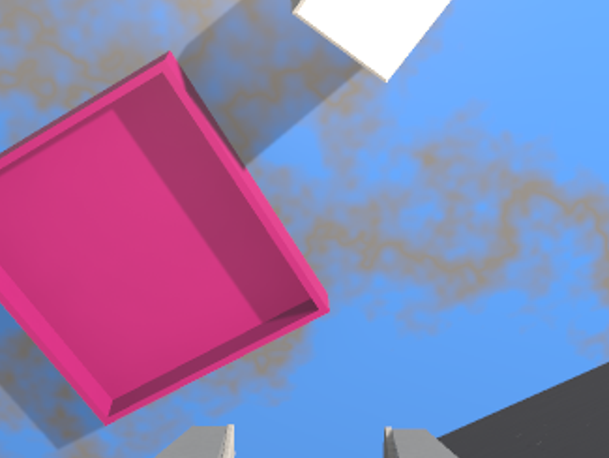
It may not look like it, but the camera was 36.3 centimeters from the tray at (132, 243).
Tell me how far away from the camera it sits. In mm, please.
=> 363
